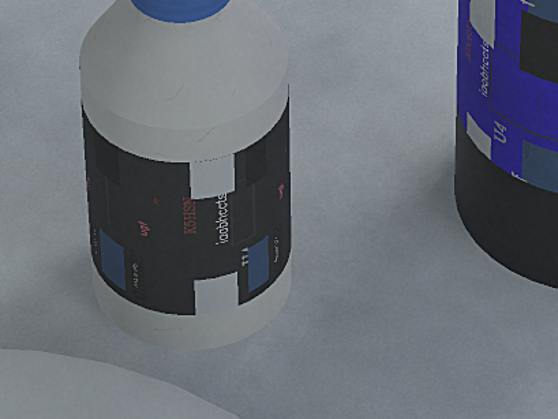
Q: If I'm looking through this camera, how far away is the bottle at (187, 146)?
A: About 1164 millimeters
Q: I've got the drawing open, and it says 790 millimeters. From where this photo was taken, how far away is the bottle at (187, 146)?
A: 790 millimeters
